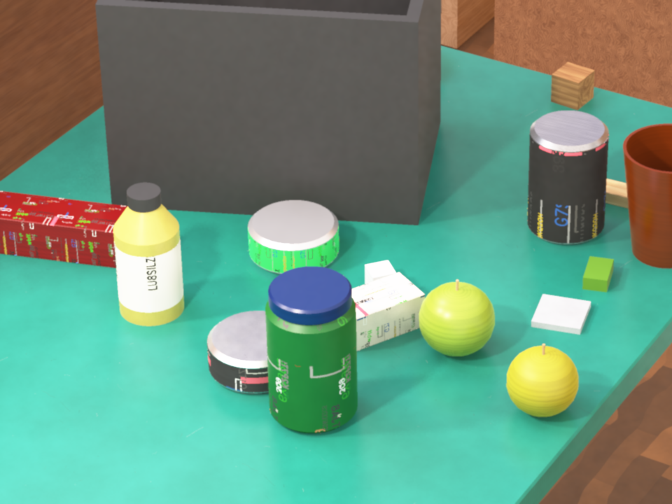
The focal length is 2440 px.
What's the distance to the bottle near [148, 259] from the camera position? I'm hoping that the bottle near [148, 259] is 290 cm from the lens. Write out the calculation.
Physical span ≈ 5.7 cm
Endpoints: (116, 256), (180, 251)
Apparent span = sqrt((180 - 116)^2 + (256 - 251)^2) = 64 px
Depth = focal length * physical span / apparent span = 2440 * 5.7 / 64 = 217.3 cm
